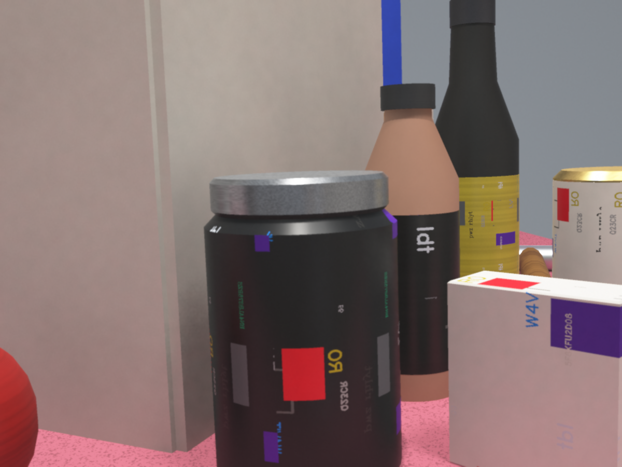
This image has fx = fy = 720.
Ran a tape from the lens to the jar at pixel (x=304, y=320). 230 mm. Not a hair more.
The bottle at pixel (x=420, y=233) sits 329 mm from the camera.
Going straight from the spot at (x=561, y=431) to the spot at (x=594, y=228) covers 98 mm.
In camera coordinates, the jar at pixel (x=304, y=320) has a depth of 230 mm.
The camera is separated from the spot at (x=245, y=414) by 240 mm.
